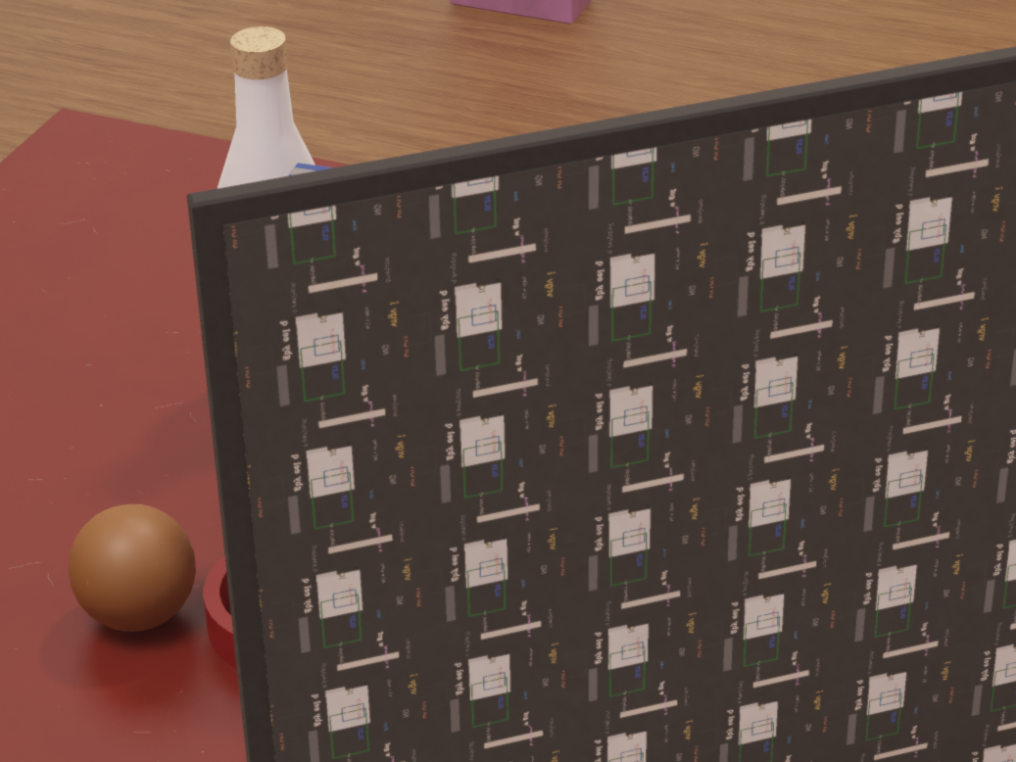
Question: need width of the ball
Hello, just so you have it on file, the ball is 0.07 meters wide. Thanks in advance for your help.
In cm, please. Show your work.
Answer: Physical size = 7.0 cm (from the question)
So the width is 7.0 cm.
